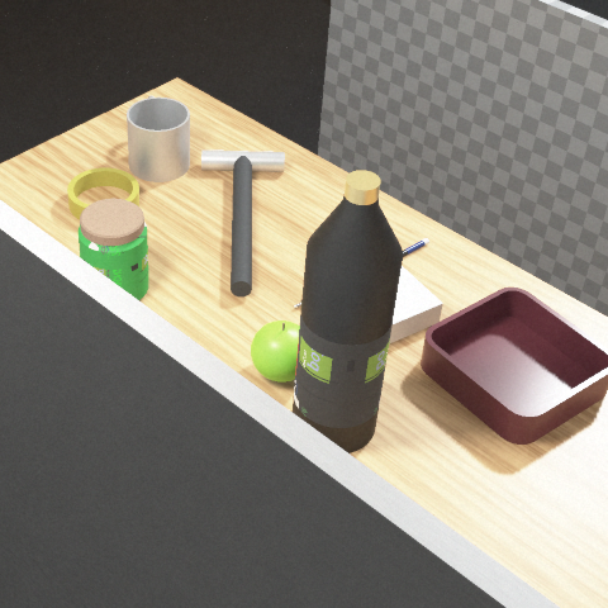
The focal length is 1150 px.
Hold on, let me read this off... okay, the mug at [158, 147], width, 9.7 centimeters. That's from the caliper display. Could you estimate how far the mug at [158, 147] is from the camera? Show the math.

True span = 9.7 cm, as given
Edge pixels: (128, 139), (189, 139)
Span in pixels = 189 - 128 = 61 px
Depth = focal length * true span / span in pixels = 1150 * 9.7 / 61 = 182.9 cm
